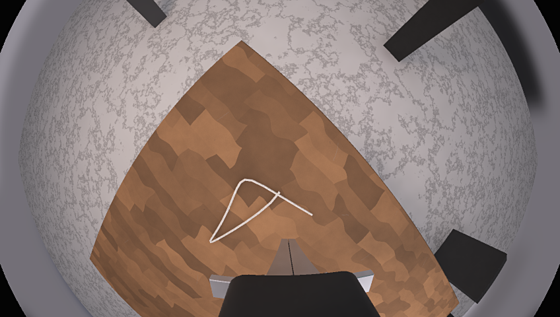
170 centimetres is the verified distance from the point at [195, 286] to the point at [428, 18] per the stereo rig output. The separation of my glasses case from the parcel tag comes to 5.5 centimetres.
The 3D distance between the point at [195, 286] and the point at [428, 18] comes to 170 centimetres.
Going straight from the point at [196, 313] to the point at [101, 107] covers 208.3 centimetres.
